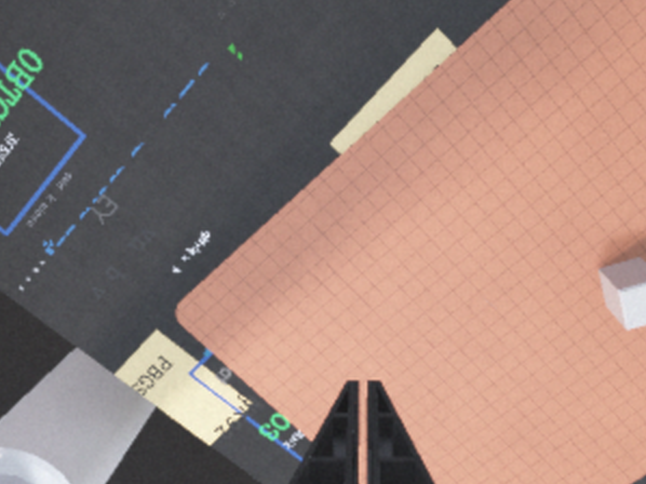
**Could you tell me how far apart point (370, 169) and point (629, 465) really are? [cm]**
About 27.2 cm apart.

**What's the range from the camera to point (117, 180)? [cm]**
34.1 cm or so.

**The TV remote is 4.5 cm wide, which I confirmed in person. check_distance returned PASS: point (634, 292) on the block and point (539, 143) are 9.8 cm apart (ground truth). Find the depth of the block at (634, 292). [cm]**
The camera is 29 cm from the block at (634, 292).

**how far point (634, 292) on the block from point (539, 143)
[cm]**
Straight line: 9.8 cm.

